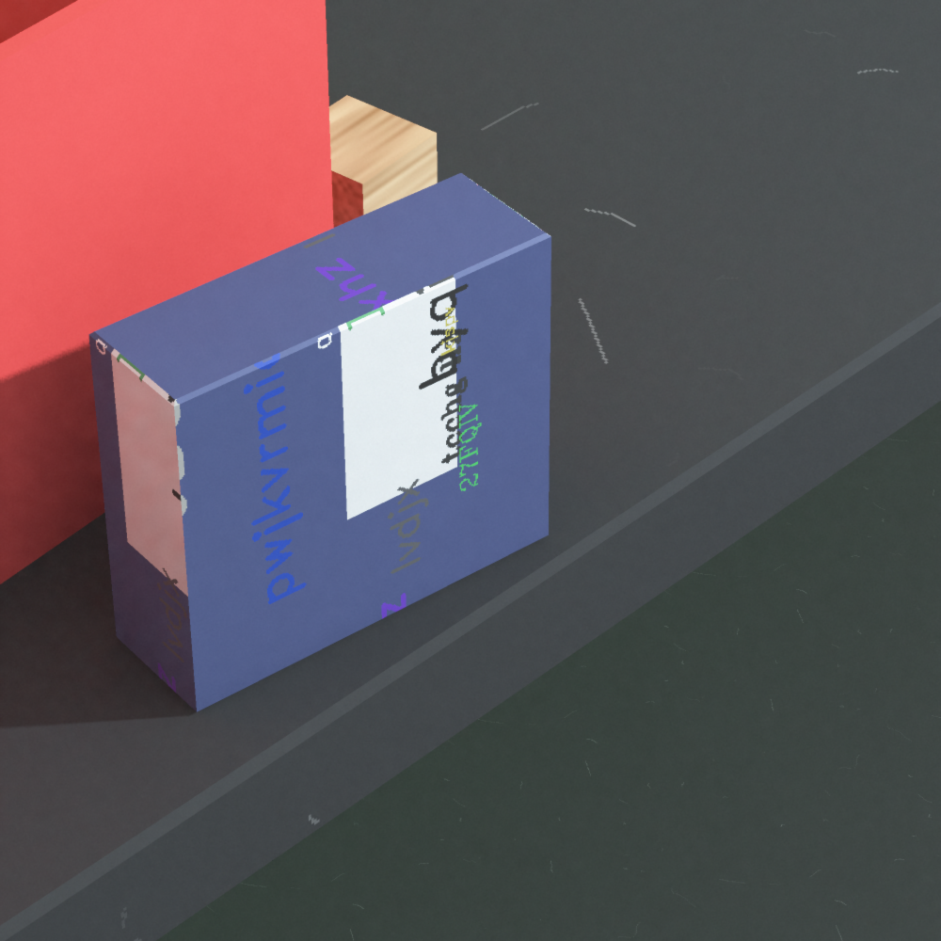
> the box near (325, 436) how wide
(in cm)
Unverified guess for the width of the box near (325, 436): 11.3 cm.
I'd say 9.7 cm.
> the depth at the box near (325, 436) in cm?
About 67.2 cm from the camera.
